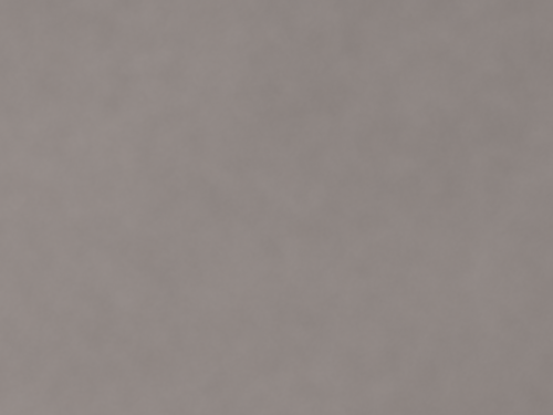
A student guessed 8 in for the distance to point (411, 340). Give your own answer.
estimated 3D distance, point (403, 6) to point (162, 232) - 2 in
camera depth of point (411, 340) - 11 in
